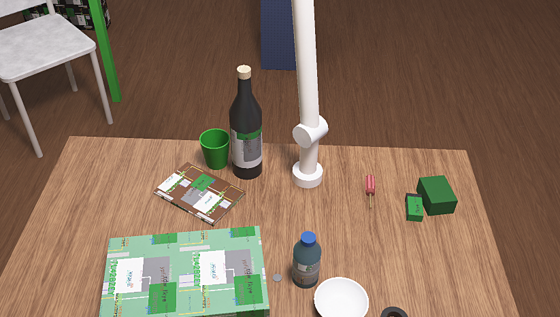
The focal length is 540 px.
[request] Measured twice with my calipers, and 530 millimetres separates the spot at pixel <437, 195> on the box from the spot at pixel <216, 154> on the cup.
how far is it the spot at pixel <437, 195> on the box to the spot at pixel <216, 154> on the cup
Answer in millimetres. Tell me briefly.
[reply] It comes to 530 millimetres.
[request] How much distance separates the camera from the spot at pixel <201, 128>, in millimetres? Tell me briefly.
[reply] The depth is 2762 millimetres.
